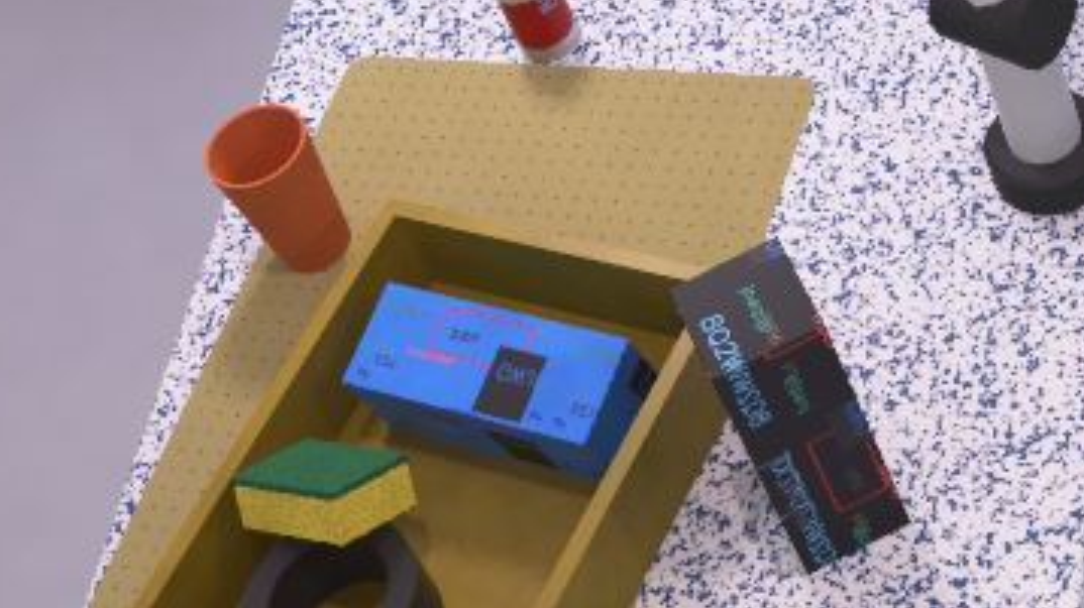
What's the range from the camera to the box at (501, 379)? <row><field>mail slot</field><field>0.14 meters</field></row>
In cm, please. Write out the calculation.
Physical span ≈ 9.0 cm
Edges: (480, 449), (517, 312)
Apparent span = sqrt((517 - 480)^2 + (449 - 312)^2) = 142 px
Focal length ≈ 2940 px
Distance from the camera = focal length * physical span / apparent span = 2940 * 9.0 / 142 = 186.3 cm
